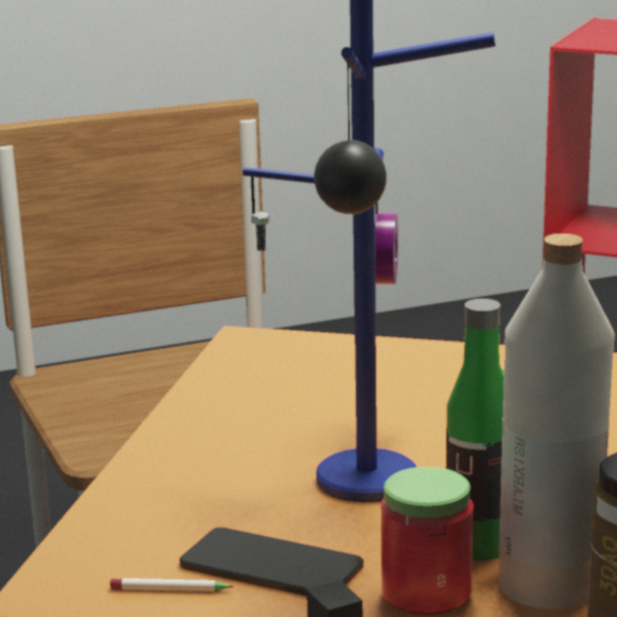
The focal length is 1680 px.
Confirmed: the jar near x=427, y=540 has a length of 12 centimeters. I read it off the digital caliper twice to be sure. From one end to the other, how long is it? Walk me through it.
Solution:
True size = 12.0 cm (given)
There's nothing to calculate: the length is 12.0 cm.
